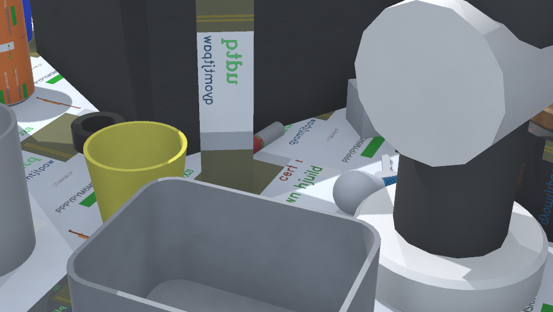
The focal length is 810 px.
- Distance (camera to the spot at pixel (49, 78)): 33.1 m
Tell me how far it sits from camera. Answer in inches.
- I think there's been a mix-up: it looks like 33.1 inches, not 33.1 m.
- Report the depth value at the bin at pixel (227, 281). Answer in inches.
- Maybe 21 inches.
